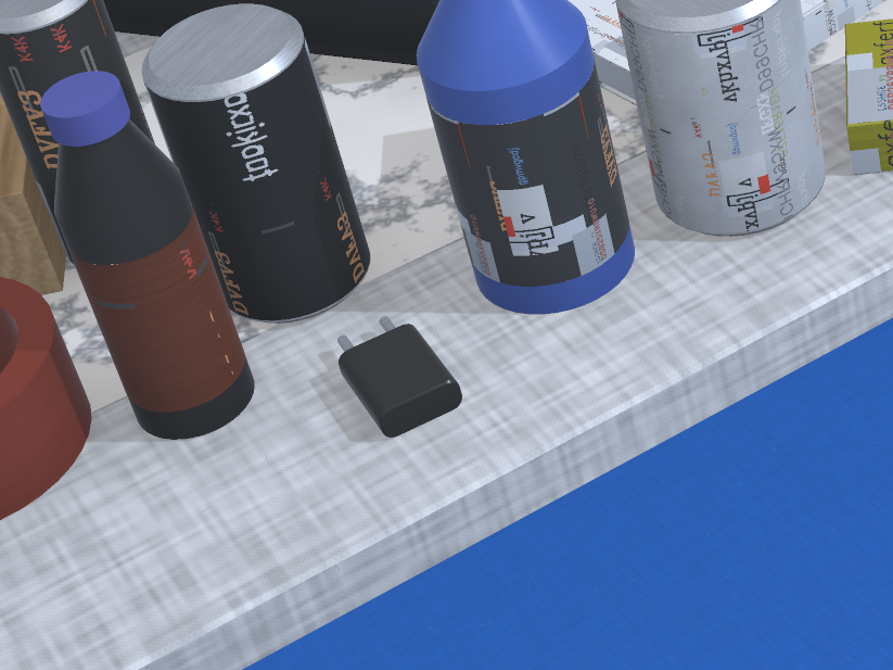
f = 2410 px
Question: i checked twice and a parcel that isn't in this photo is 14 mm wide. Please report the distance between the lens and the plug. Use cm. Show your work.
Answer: True size ≈ 3.5 cm
Endpoints: (359, 399), (431, 349)
Size in the image = √((431 - 359)² + (399 - 349)²) = 88 px
Depth = focal length · true size / size in the image = 2410 · 3.5 / 88 = 95.9 cm
